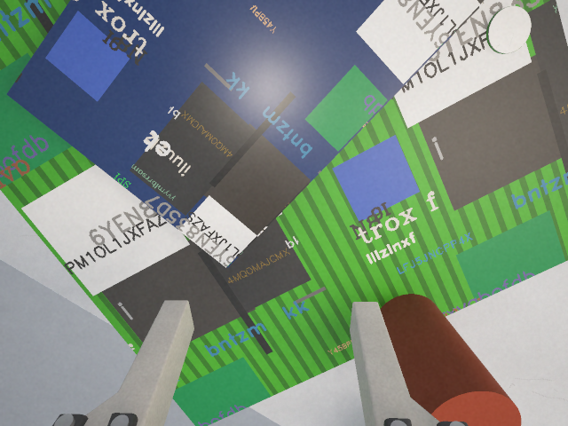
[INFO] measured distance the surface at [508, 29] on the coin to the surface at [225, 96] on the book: 14 centimeters
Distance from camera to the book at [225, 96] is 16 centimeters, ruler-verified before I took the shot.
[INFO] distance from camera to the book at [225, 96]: 16 centimeters
